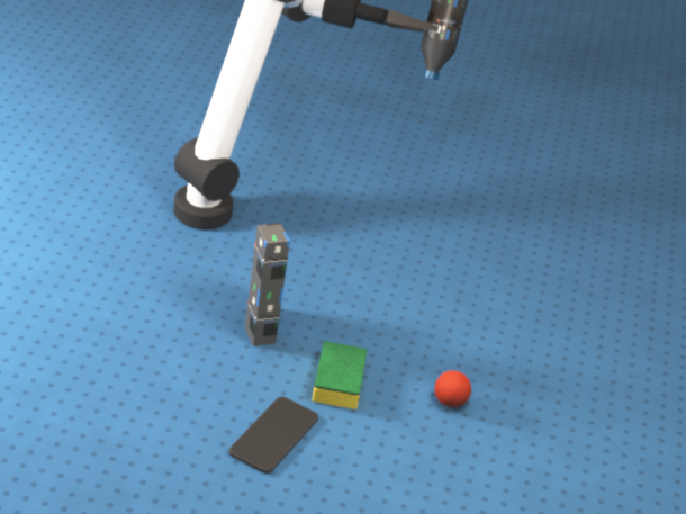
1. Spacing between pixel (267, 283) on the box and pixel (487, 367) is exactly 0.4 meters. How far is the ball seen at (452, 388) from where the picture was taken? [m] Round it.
The camera is 2.2 meters from the ball seen at (452, 388).
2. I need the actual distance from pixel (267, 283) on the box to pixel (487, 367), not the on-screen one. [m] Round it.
Straight line: 0.4 meters.
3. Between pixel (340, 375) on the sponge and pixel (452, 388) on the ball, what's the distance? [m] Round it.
I get 0.2 meters.
